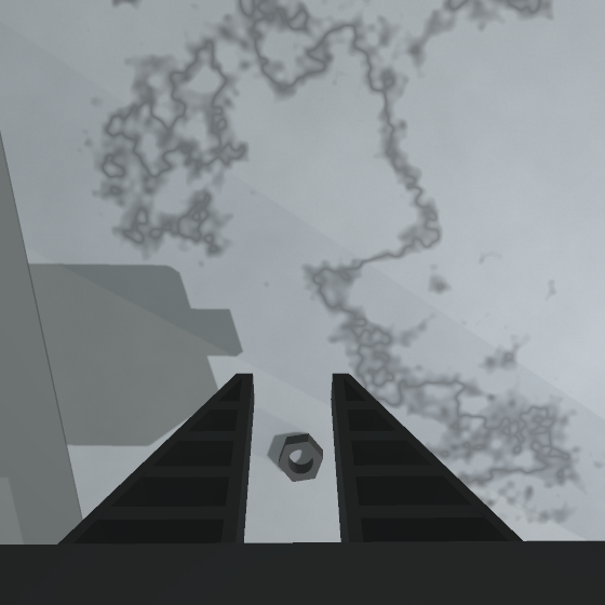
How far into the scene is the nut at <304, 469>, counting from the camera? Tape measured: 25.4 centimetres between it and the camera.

25.4 centimetres

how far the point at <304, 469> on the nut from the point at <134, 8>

22.9 centimetres

